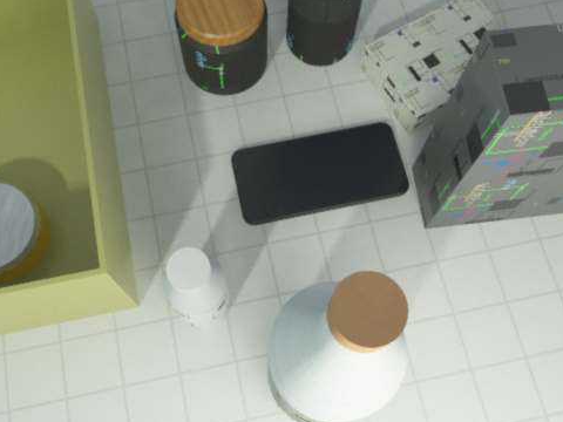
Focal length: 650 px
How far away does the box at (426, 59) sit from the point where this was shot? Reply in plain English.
The depth is 0.596m.
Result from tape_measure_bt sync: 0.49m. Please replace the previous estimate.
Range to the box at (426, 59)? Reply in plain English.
0.49m, going by the figure you gave.
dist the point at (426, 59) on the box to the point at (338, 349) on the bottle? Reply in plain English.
It comes to 0.321m.
